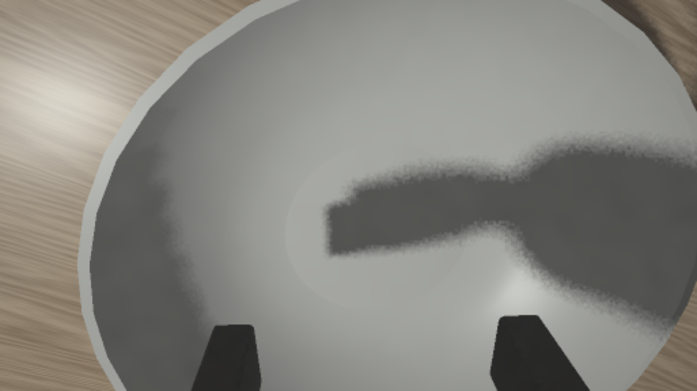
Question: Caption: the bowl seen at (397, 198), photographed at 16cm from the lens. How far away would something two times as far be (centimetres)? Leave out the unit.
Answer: 32

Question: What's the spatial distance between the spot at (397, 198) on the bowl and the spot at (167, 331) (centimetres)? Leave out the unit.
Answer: 9.6

